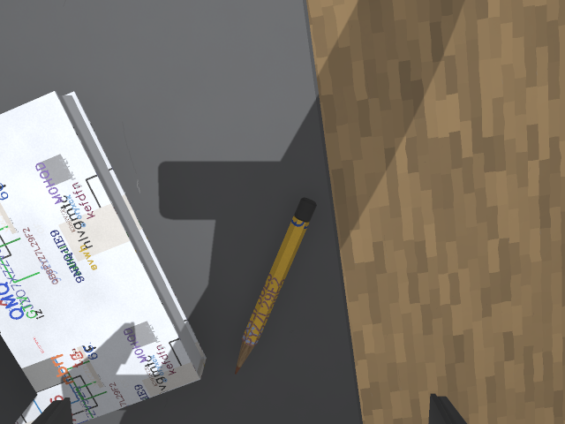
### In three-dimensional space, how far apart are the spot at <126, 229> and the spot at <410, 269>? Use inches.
~39.3 in

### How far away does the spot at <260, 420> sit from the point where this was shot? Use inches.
~11.5 in

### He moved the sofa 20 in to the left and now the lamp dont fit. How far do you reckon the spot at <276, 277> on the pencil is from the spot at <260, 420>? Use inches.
~3.9 in

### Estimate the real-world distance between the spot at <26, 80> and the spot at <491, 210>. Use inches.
~42.5 in

